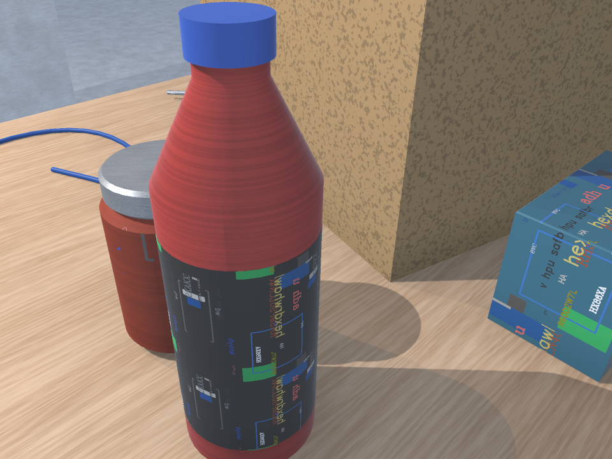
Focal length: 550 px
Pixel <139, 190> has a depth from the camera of 25.1 cm.
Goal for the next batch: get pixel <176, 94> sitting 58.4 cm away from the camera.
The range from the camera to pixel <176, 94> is 63.3 cm.
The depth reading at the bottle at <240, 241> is 18 cm.
